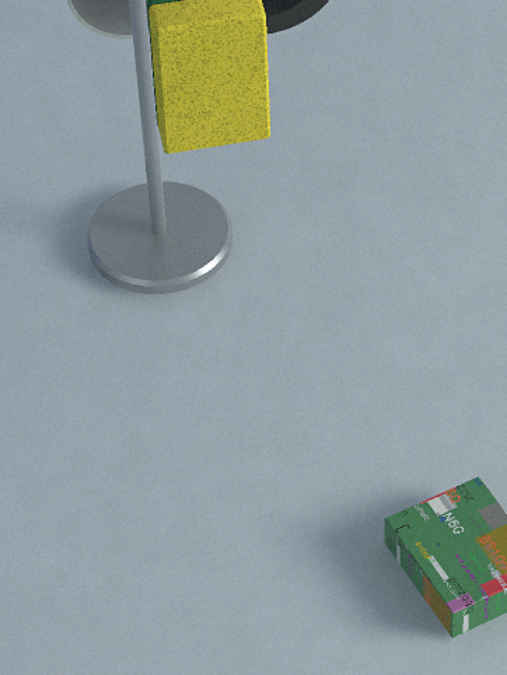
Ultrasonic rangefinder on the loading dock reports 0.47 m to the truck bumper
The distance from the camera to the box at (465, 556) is 1.72 m.
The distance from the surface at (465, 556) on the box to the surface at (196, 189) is 0.4 m.
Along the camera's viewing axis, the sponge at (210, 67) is 1.64 m out.
